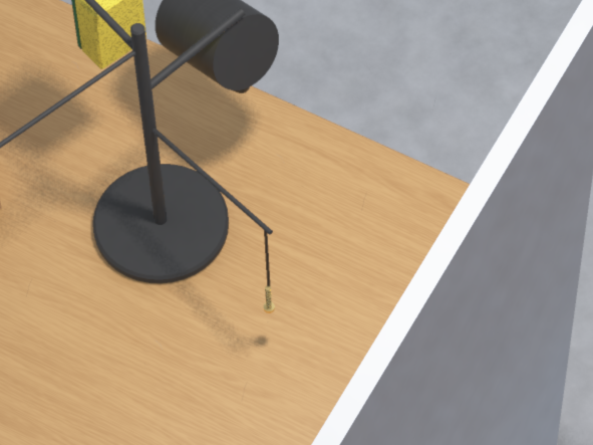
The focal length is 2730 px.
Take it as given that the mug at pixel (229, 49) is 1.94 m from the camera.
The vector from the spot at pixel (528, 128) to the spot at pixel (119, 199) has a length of 0.44 m.
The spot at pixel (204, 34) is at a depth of 1.94 m.
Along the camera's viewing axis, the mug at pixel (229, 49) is 1.94 m out.
